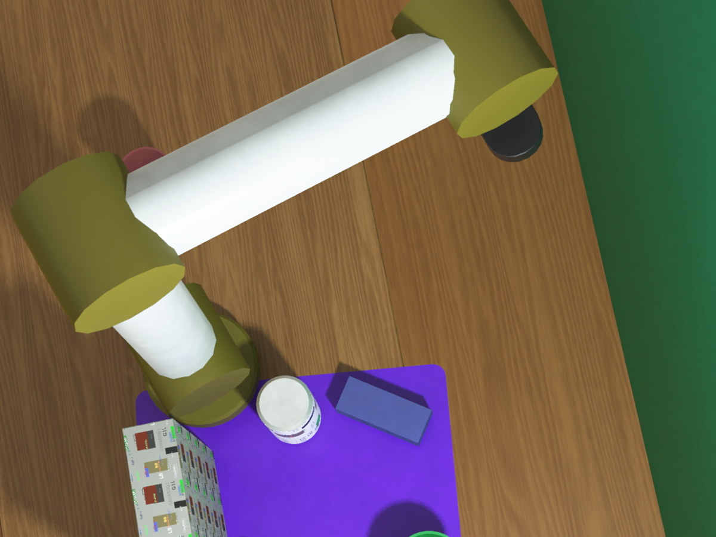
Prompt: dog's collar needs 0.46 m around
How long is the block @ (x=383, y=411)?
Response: 0.11 m.

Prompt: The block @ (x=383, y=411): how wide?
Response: 0.05 m.

